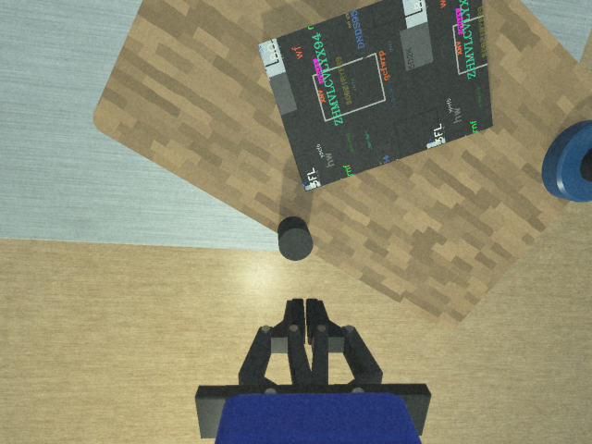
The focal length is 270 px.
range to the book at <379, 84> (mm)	256
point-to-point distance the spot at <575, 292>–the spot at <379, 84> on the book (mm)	1871
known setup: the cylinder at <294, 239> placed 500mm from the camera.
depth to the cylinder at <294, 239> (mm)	500
